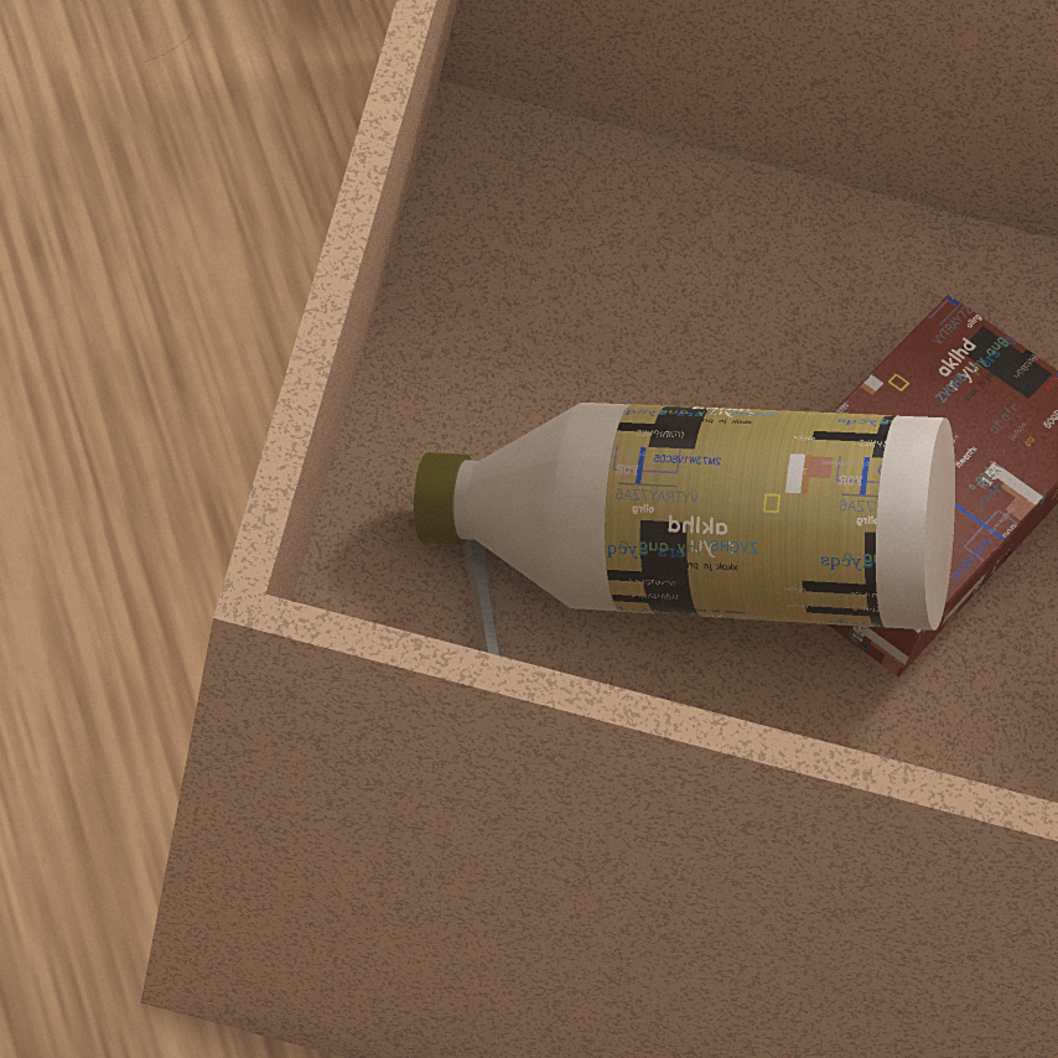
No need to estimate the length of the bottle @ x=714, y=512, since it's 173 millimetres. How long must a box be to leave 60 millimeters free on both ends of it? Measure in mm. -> 293 millimeters
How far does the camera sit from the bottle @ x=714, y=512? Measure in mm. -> 1159 millimeters
